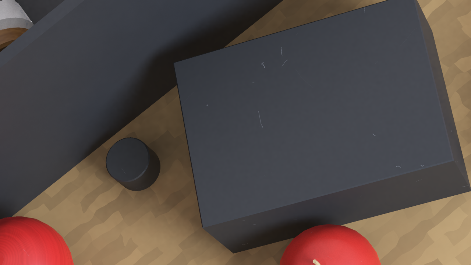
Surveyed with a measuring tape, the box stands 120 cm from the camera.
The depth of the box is 120 cm.
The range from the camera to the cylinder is 130 cm.
